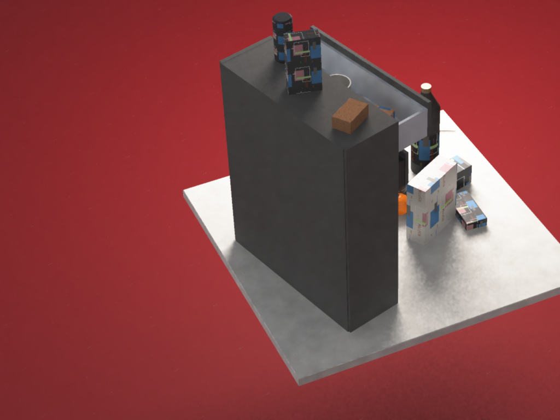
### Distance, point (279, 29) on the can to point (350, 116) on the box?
0.35 m

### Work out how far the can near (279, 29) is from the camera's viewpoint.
4.12 m

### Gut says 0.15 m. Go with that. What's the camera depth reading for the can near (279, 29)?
4.12 m

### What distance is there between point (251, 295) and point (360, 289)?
0.37 m

